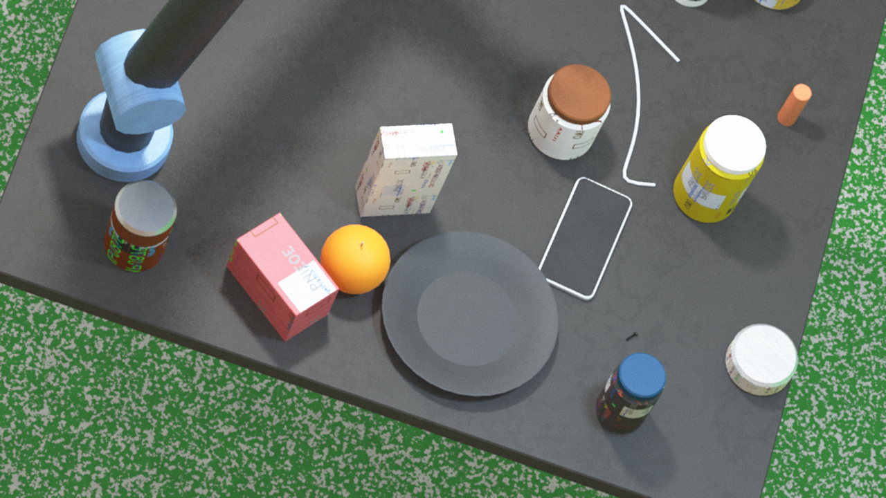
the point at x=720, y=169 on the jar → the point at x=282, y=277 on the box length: 56 centimeters
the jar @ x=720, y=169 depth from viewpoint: 463 centimeters
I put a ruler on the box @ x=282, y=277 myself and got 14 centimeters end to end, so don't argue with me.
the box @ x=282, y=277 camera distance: 464 centimeters
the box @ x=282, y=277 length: 14 centimeters
